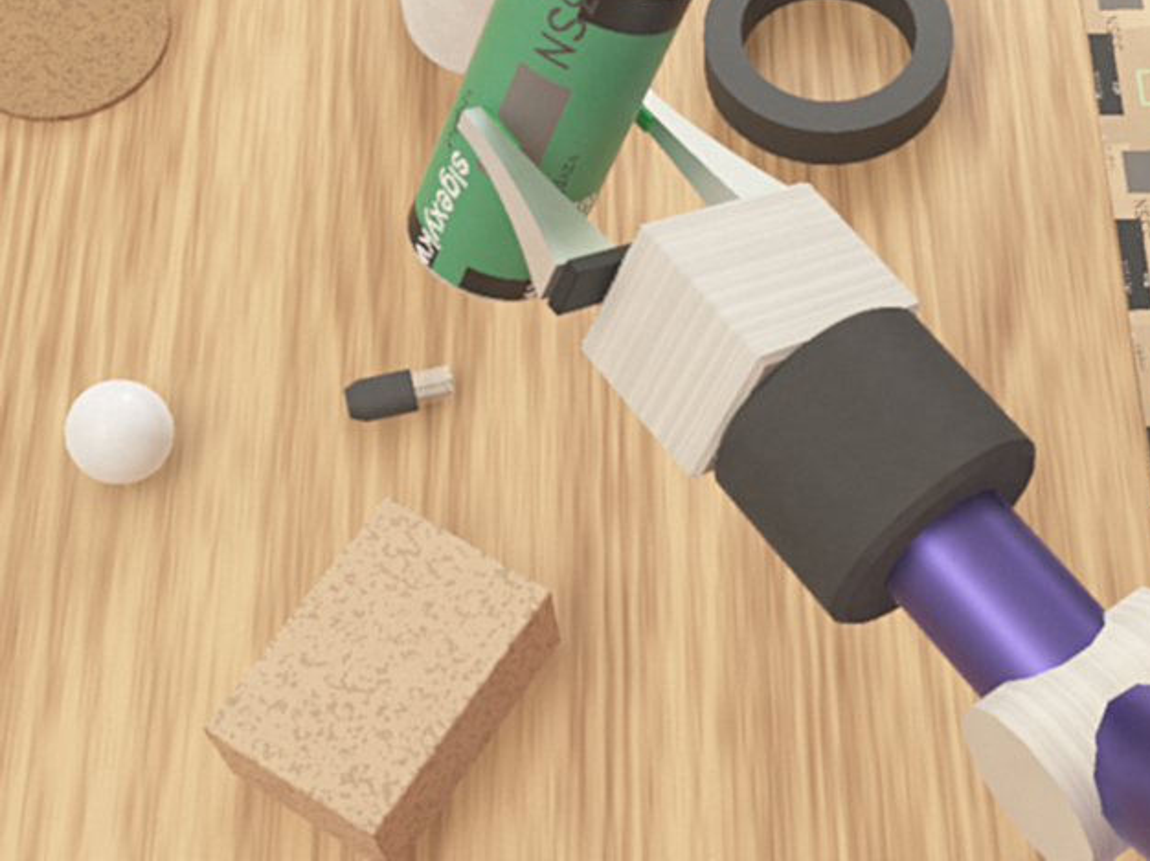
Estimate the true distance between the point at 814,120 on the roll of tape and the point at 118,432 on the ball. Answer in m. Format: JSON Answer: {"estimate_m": 0.307}
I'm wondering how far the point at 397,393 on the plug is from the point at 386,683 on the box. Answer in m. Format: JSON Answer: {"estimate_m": 0.14}
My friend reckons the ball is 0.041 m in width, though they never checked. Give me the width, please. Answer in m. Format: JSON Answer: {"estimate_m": 0.038}
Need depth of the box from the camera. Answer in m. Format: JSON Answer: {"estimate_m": 0.726}
